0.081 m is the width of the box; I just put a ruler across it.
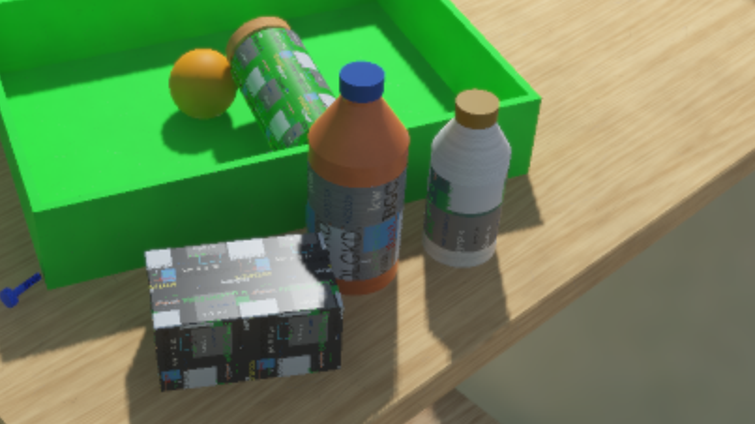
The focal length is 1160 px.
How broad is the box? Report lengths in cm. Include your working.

True size = 8.1 cm, as given
There's nothing to calculate: the width is 8.1 cm.
